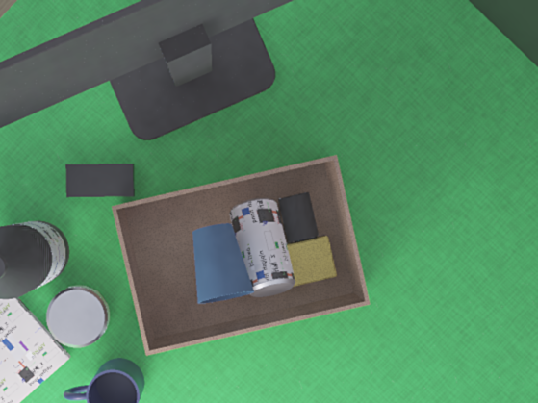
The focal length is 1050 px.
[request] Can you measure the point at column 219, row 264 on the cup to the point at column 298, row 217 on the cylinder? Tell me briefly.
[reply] Somewhere around 0.5 feet.
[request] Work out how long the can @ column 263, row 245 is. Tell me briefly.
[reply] 0.4 feet.
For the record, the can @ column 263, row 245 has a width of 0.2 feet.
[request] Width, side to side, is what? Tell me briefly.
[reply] 0.2 feet
